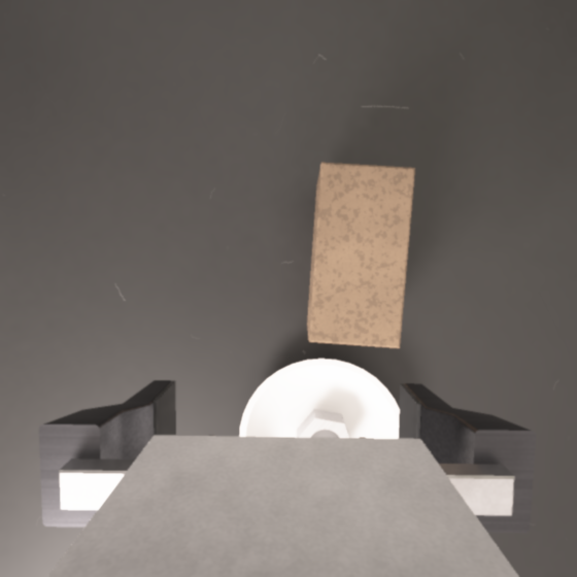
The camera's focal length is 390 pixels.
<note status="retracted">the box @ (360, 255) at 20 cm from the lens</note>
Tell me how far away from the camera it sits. approximately 16 cm
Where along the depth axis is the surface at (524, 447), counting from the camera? approximately 9 cm
